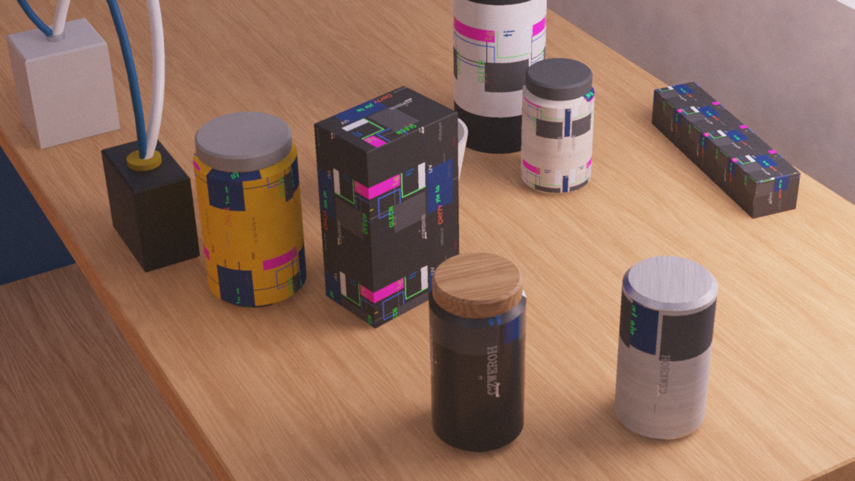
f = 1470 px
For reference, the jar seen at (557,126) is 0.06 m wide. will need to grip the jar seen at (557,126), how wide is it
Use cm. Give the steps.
Actual size = 6.0 cm, as given
No estimate is needed, so the answer is 6.0 cm.
